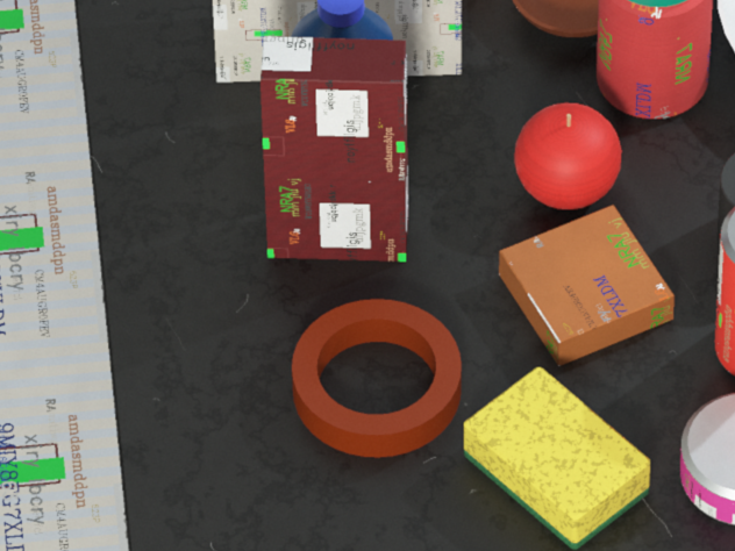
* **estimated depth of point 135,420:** 3.9 meters
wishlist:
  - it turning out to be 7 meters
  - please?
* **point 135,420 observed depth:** 3.9 meters
